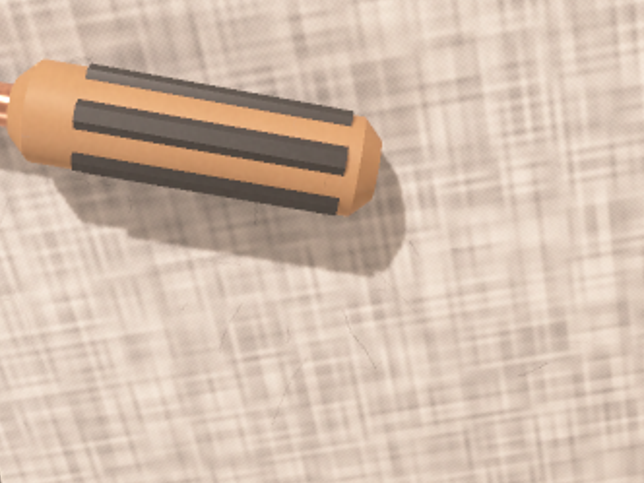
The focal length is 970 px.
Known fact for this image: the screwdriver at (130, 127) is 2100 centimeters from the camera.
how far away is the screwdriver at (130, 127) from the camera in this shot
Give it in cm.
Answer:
Roughly 14 centimeters. The 2100 centimeters figure must have the wrong number or unit.
